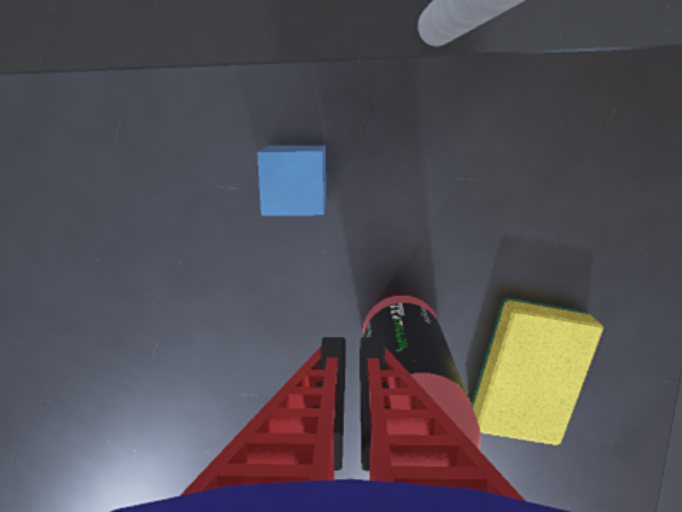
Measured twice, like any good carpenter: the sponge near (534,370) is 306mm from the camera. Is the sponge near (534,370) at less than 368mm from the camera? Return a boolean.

true

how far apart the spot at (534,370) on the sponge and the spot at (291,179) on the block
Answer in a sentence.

It comes to 185mm.

